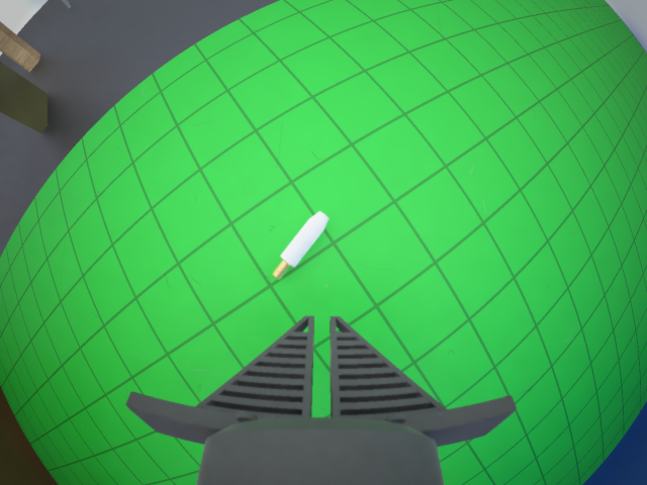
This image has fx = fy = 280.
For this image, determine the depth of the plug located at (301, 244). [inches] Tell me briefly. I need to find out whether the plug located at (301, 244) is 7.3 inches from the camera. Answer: About 5.7 inches.
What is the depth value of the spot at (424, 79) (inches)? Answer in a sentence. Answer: It's about 6.5 inches away.
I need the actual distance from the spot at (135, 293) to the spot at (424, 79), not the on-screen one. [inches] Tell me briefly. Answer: ~9.9 inches
